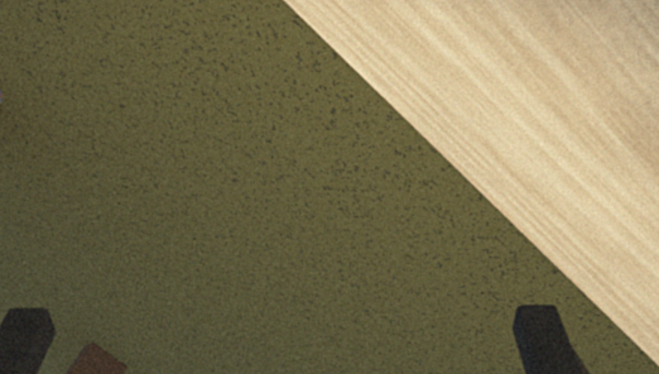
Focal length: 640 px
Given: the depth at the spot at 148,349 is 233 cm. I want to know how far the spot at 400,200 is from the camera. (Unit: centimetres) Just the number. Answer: 121
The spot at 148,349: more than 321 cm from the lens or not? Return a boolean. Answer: false
